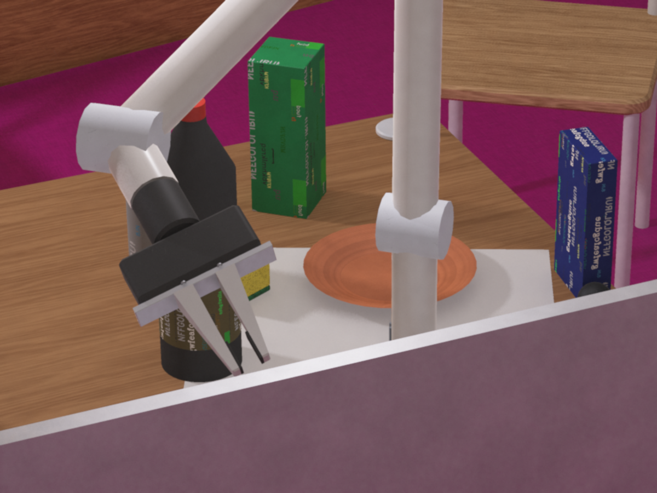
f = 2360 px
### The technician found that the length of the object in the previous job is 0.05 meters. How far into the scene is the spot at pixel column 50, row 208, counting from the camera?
The depth is 2.87 meters.

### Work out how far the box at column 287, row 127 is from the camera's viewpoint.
The depth is 2.79 meters.

